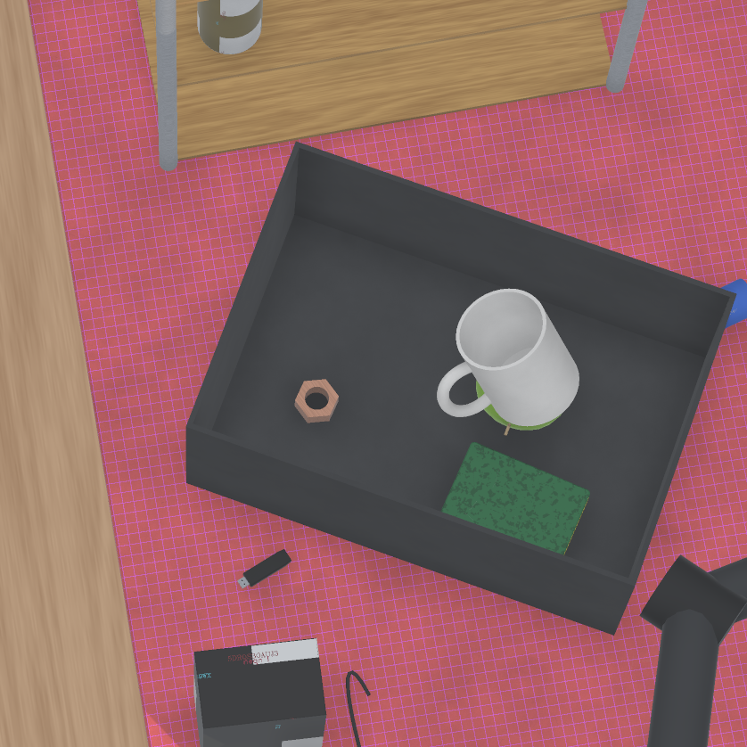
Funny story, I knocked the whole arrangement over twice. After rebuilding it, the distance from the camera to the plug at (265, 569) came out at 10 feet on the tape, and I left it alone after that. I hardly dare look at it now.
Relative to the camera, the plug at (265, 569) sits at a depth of 10 feet.
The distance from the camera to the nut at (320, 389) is 10 feet.
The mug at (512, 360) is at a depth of 10 feet.
